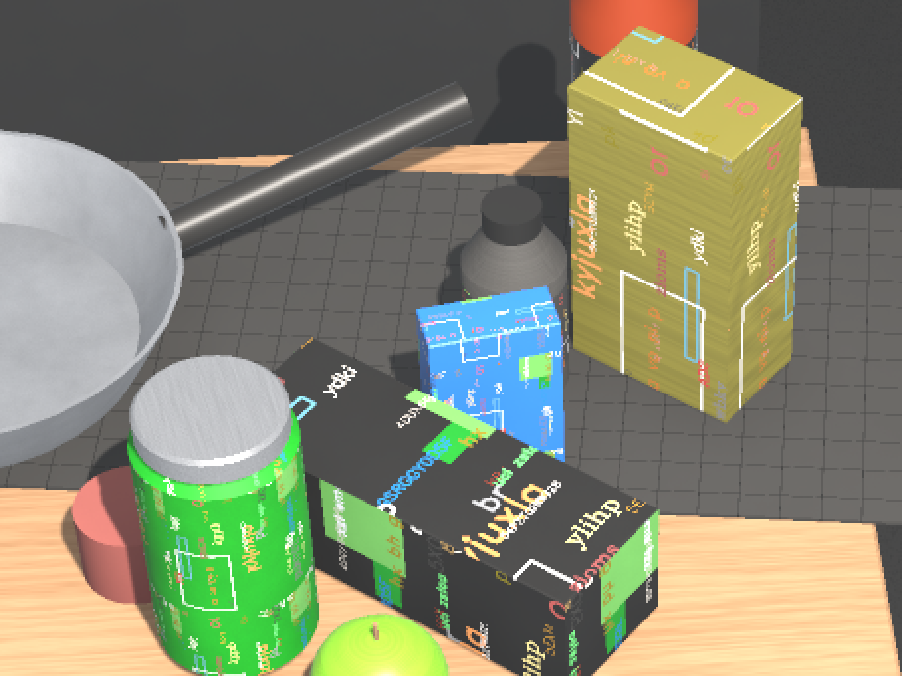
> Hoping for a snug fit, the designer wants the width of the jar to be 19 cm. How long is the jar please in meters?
0.15m
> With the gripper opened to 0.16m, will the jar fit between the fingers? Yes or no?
yes
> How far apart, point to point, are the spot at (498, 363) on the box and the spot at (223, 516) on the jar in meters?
0.19m
